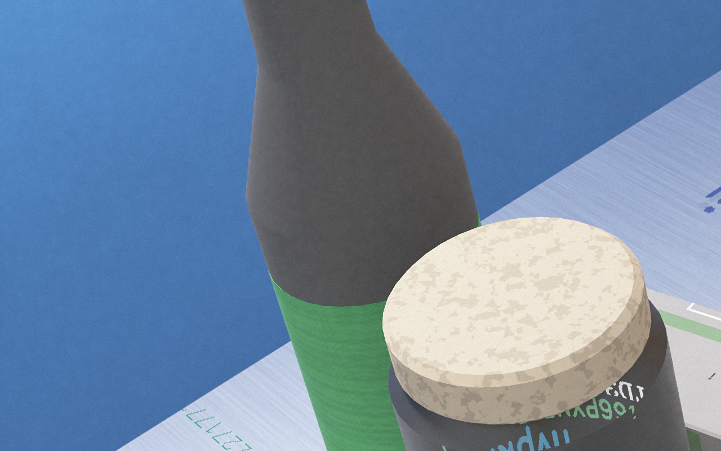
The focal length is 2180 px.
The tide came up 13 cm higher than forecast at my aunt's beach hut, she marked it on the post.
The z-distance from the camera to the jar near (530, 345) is 49.5 cm.
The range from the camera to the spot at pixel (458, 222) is 58.1 cm.
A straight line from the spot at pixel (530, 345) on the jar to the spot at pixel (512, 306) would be 1.6 cm long.
